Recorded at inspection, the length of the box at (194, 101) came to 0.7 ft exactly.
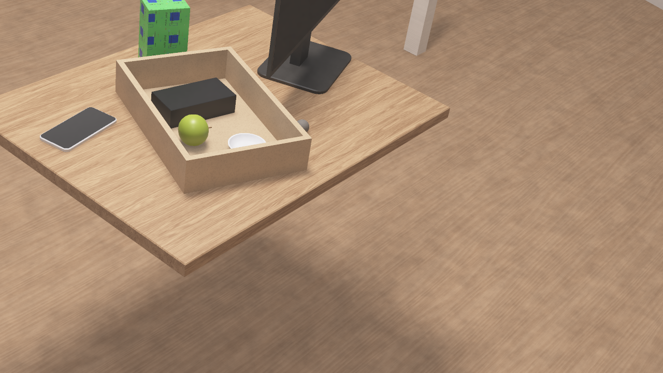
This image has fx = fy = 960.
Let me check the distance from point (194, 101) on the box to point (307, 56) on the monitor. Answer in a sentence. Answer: It comes to 1.7 ft.
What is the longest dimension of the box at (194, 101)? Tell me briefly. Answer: Based on your figure, 0.7 ft.
